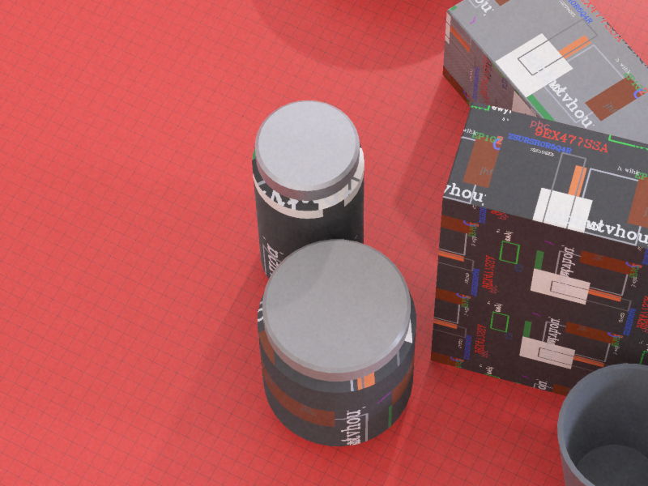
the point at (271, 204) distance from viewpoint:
112cm
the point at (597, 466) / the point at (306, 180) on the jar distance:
23.5cm
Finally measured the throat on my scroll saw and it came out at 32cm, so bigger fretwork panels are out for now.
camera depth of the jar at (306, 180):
109.8cm
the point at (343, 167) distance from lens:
110.1cm
